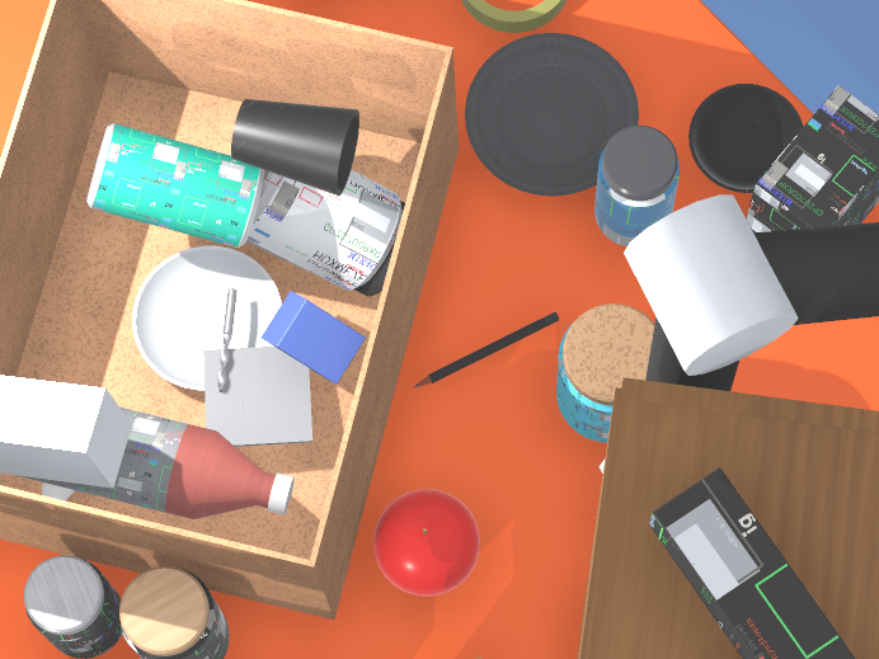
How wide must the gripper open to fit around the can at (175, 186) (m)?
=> 0.07
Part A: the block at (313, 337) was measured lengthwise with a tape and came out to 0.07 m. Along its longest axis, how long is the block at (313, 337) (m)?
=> 0.07
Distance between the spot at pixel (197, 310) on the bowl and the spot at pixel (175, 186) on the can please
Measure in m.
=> 0.19
